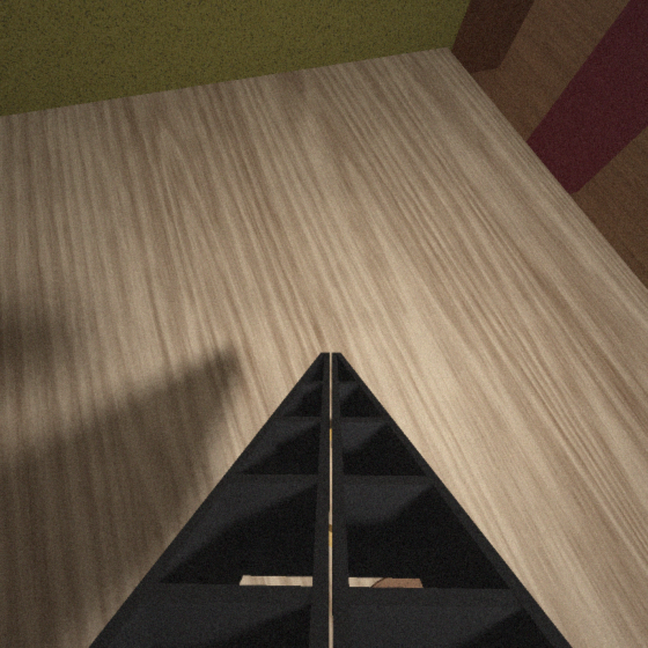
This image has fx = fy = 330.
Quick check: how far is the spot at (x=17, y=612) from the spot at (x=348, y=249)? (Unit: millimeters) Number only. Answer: 439
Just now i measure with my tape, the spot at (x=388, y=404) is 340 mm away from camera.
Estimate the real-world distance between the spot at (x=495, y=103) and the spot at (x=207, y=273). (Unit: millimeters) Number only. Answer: 2450
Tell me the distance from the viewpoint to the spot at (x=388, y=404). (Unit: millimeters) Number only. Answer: 340
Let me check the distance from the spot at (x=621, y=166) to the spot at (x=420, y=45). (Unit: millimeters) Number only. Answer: 2132
